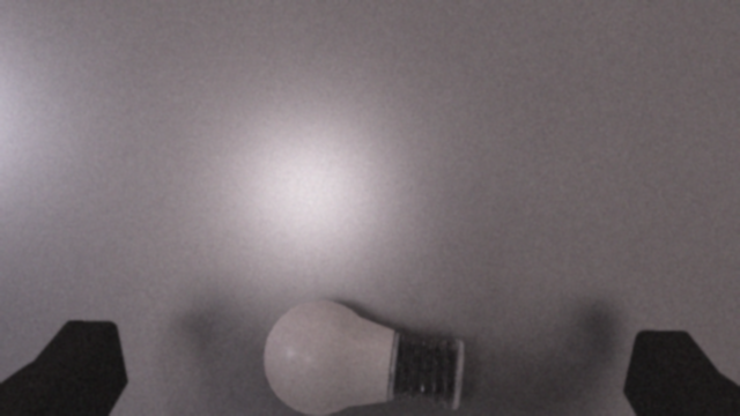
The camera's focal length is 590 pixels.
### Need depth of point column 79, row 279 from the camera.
13.9 cm.

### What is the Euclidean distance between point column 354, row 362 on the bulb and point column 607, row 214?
6.3 cm.

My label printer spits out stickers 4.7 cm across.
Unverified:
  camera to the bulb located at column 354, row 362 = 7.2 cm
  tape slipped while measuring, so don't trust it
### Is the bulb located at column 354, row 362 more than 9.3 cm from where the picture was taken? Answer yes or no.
Yes.

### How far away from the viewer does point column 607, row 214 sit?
12.8 cm.

